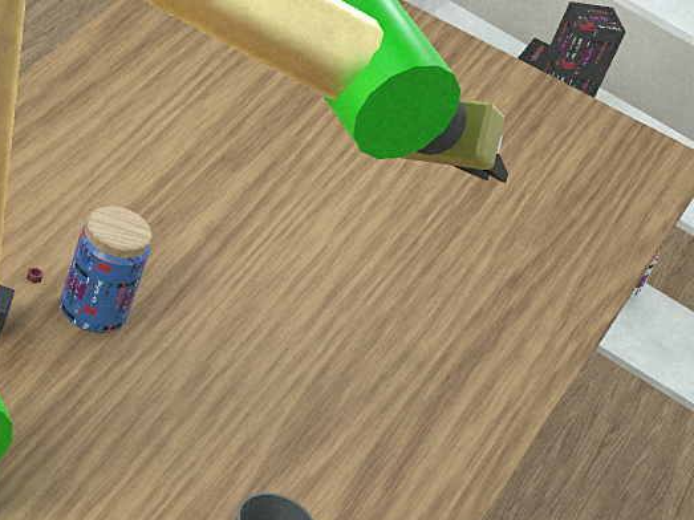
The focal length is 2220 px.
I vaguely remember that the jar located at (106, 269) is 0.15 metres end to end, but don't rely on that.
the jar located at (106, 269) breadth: 0.07 metres.
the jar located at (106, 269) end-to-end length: 0.14 metres.
